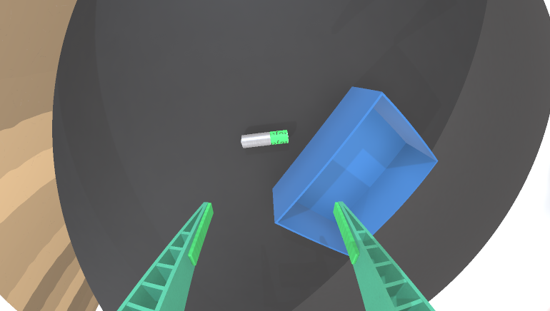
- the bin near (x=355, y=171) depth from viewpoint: 24.7 cm.
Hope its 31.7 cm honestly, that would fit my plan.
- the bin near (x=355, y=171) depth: 24.7 cm.
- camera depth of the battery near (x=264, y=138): 21.5 cm.
